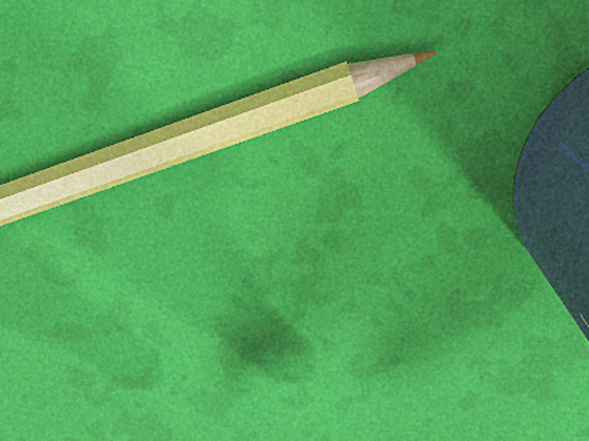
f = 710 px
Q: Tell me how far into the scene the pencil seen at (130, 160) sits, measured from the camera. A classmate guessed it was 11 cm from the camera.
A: 13.4 cm.
